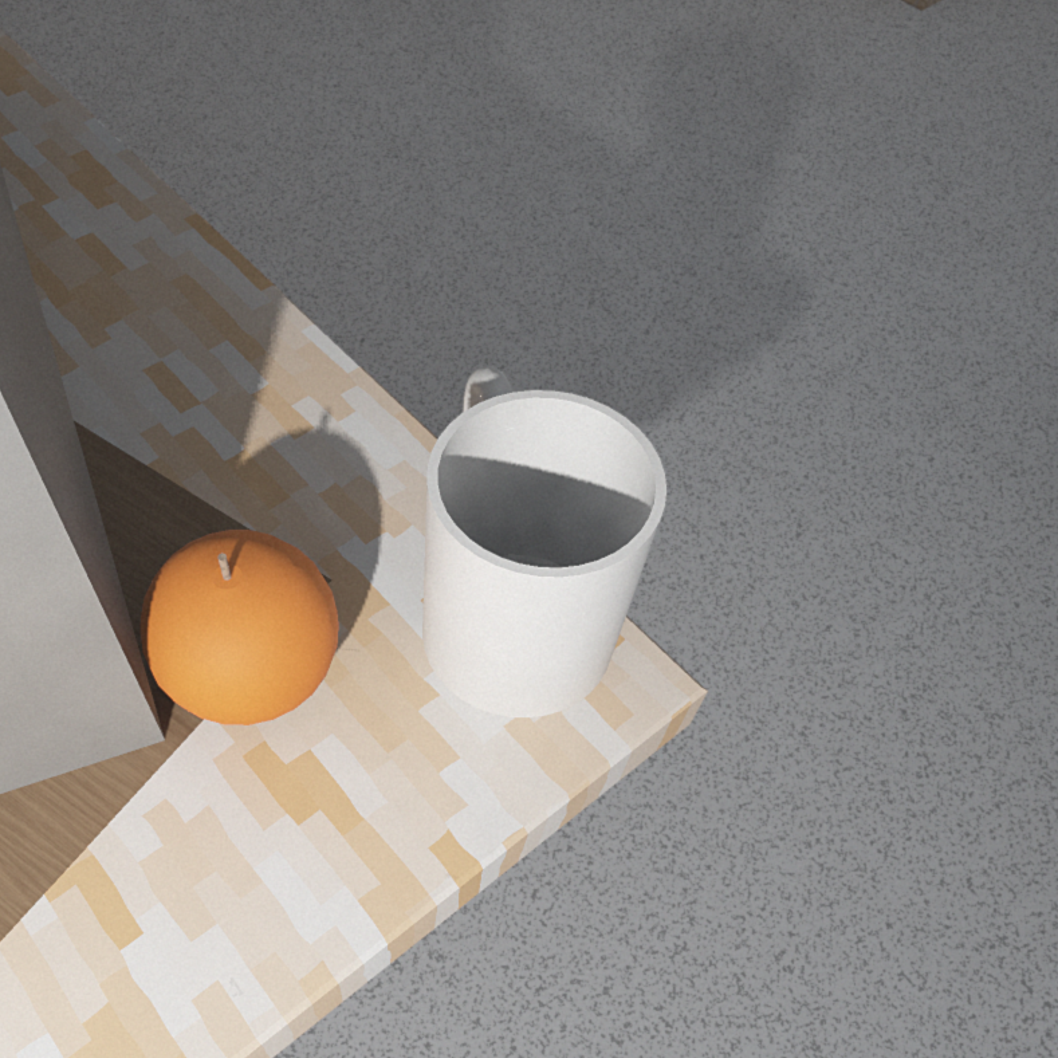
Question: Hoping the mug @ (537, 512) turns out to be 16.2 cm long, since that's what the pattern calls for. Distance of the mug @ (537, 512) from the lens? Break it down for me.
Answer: Actual span: about 10.4 cm
Endpoints: (469, 703), (577, 396)
Span in the image = sqrt((577 - 469)^2 + (703 - 396)^2) = 325 px
Focal length: about 1030 px
Depth = focal length * actual span / span in the image = 1030 * 10.4 / 325 = 33.0 cm
